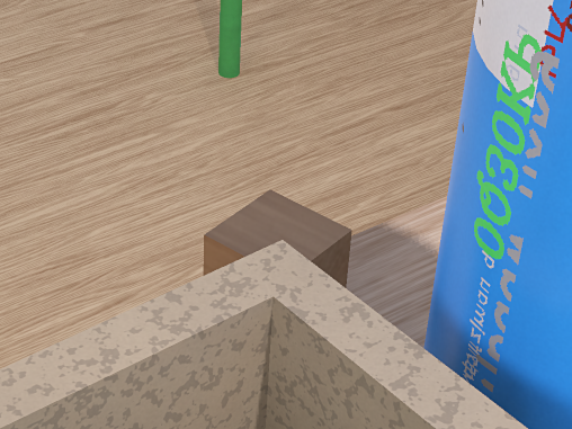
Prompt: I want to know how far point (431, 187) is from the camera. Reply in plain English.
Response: Point (431, 187) sits 63.4 in from the camera.

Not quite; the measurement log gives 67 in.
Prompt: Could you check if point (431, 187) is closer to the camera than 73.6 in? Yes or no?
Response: Yes

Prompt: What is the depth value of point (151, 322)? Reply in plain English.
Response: Along the camera's viewing axis, point (151, 322) is 10.6 in out.

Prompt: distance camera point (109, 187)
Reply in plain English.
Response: Seen from the camera, point (109, 187) lies at a depth of 65.7 in.

